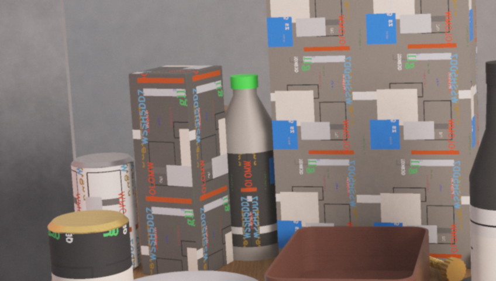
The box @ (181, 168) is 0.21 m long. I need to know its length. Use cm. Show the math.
True size ≈ 21.0 cm (your figure)
No estimate is needed, so the answer is 21.0 cm.
